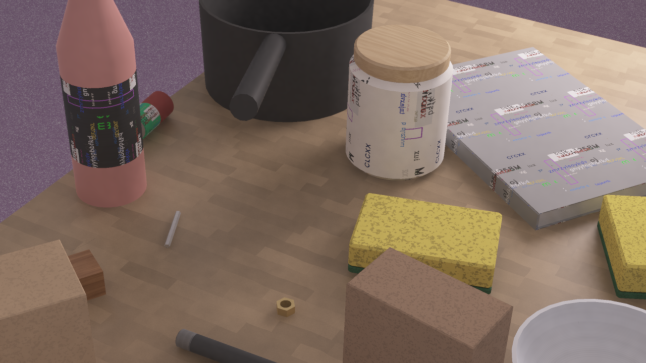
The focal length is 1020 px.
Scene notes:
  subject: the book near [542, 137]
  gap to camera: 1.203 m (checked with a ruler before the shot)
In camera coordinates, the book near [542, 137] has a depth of 1.203 m.
